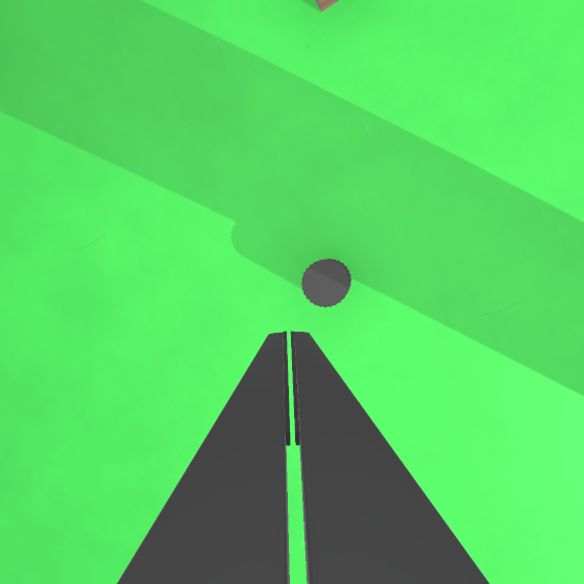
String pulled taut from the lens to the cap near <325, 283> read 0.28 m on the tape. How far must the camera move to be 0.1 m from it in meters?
0.18

